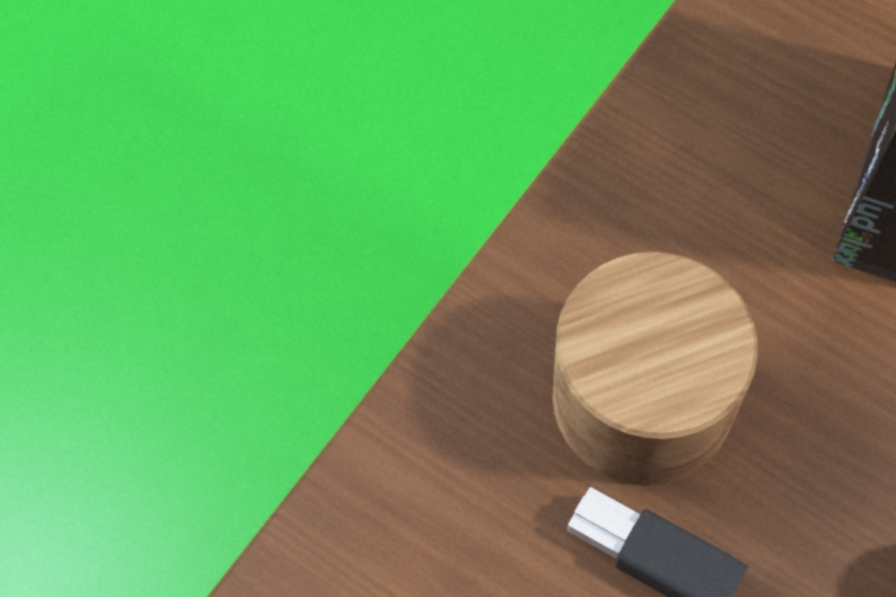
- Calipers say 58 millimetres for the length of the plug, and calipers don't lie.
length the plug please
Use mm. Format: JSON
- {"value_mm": 58}
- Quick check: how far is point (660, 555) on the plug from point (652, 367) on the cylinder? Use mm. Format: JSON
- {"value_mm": 64}
